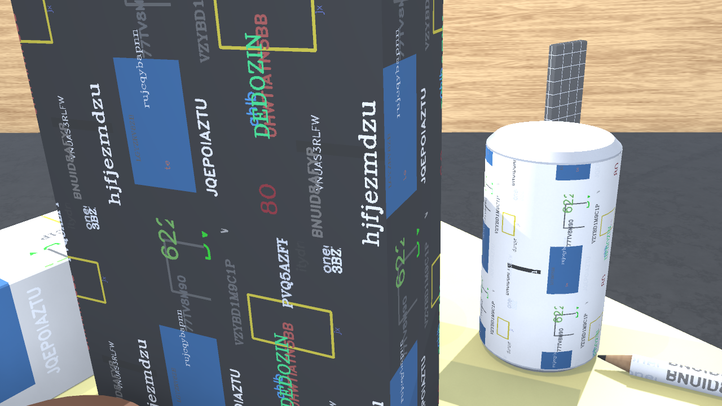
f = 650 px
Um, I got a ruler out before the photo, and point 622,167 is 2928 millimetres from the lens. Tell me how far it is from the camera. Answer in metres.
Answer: 2.928 meters
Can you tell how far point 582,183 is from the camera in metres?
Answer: 0.298 meters
